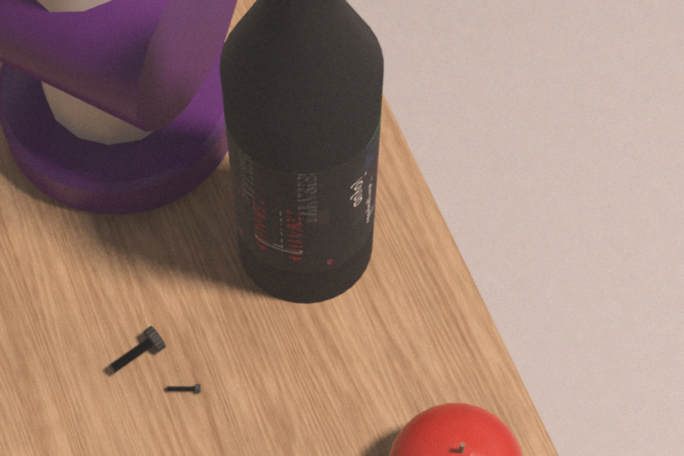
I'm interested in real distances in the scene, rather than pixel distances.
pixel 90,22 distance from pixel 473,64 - 1.22 m
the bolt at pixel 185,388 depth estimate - 0.86 m
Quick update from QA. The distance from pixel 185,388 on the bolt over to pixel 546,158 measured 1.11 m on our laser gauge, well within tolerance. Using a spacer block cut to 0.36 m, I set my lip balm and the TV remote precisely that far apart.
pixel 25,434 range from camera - 0.85 m
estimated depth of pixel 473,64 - 1.97 m
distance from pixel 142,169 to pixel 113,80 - 0.1 m
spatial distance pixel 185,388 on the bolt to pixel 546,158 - 1.11 m
